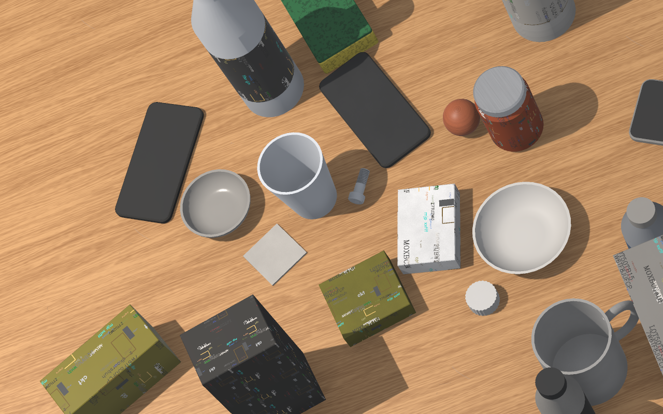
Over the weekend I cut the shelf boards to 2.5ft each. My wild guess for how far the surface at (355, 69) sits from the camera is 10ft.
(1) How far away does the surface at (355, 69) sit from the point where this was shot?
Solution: Approximately 8.3ft.
